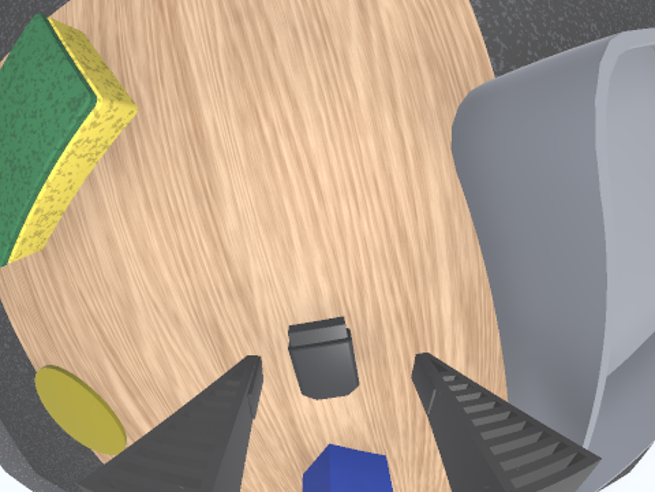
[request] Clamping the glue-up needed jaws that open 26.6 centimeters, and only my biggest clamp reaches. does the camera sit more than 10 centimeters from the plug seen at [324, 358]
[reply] yes
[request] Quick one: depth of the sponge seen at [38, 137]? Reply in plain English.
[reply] The depth of the sponge seen at [38, 137] is 7.4 centimeters.
